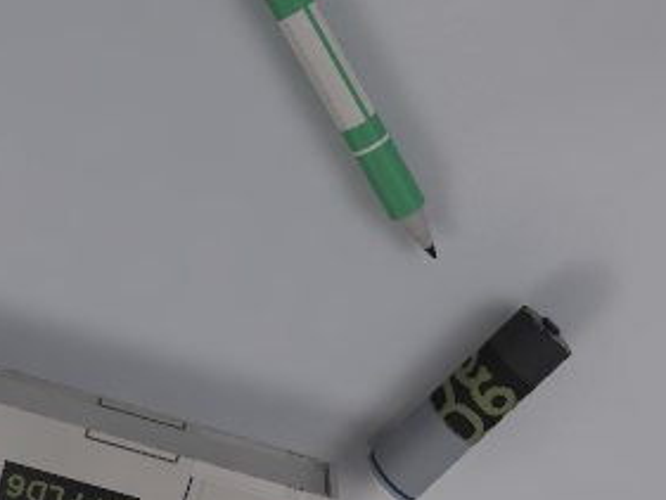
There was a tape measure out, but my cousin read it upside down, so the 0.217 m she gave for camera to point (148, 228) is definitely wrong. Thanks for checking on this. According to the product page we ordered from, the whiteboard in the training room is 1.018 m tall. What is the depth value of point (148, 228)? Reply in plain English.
That's 0.221 m.

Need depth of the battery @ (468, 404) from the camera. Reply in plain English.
Looks like 0.222 m.

